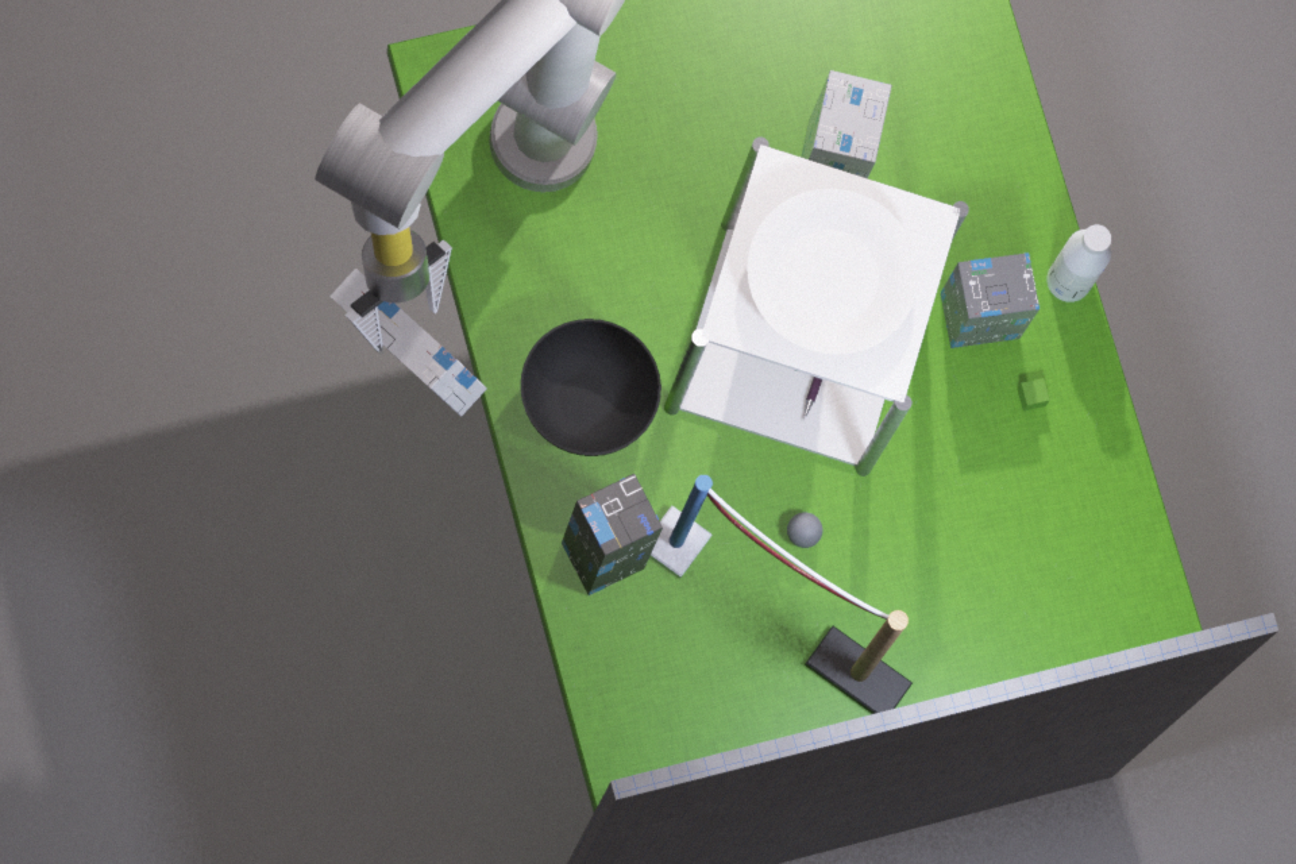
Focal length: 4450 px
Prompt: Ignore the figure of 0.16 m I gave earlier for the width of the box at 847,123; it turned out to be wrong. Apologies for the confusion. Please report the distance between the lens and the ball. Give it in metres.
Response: about 4.83 m

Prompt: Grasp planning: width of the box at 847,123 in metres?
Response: about 0.08 m

